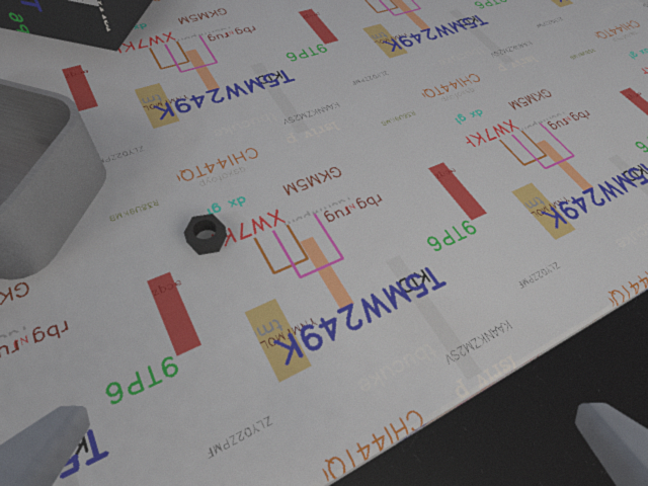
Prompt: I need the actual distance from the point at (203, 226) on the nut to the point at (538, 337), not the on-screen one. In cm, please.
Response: 15.8cm

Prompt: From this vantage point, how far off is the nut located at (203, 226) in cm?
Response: 21.8cm

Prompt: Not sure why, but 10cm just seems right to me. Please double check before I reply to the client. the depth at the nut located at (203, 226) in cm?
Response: 21.8cm

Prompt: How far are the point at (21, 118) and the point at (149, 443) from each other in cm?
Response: 16.3cm

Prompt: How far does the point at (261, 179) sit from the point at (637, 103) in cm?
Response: 24.3cm

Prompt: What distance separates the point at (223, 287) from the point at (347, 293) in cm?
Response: 5.5cm

